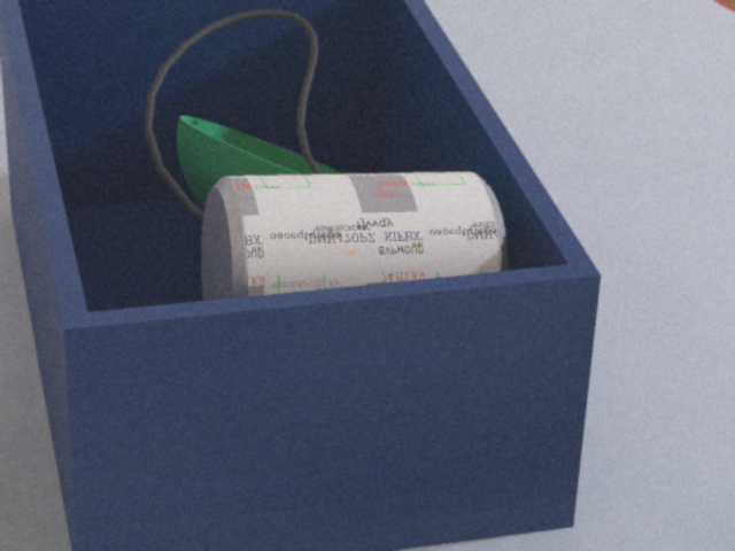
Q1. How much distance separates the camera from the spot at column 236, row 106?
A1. Roughly 100.1 centimetres from the viewpoint.

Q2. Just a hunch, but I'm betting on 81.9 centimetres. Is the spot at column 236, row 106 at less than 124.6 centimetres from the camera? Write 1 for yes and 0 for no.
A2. 1

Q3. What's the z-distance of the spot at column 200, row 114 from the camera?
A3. Depth: 99.8 centimetres.

